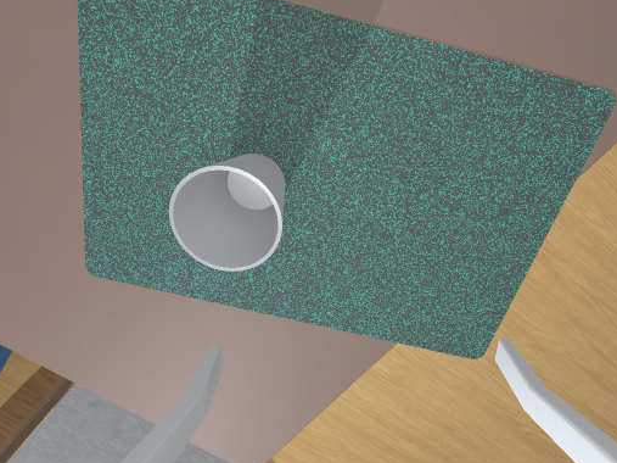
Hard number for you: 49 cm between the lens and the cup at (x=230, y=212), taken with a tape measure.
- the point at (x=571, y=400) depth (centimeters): 210.8
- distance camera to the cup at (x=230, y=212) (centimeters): 49
